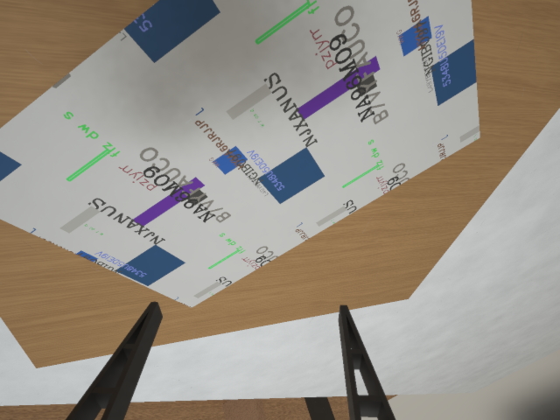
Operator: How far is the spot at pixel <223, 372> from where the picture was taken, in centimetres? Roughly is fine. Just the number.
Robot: 47
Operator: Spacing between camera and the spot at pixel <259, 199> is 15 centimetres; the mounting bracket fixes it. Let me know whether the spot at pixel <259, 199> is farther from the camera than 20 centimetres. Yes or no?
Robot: No.
